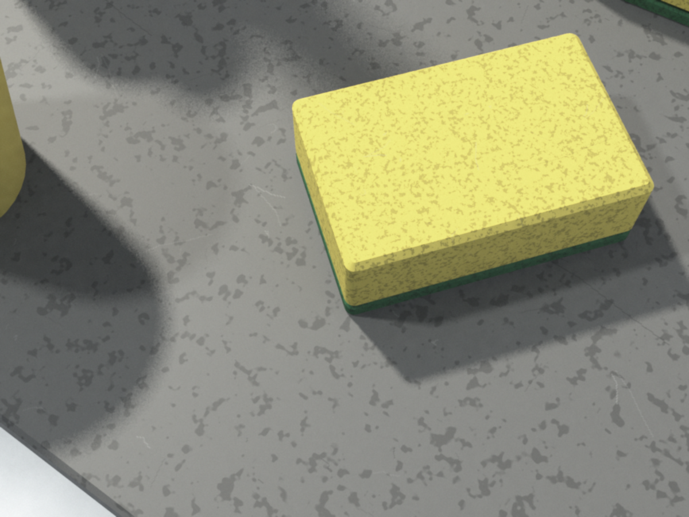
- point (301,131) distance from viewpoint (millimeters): 303
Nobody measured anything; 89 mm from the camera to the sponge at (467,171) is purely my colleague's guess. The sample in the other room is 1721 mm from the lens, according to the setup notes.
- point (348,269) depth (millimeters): 282
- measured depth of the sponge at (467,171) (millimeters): 295
